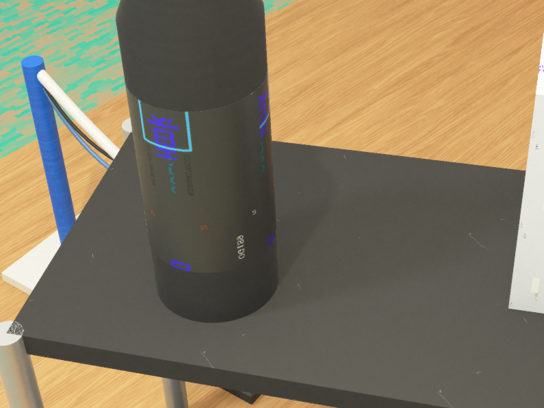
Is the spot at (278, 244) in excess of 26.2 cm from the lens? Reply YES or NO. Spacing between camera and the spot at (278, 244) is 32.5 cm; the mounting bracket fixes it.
YES.

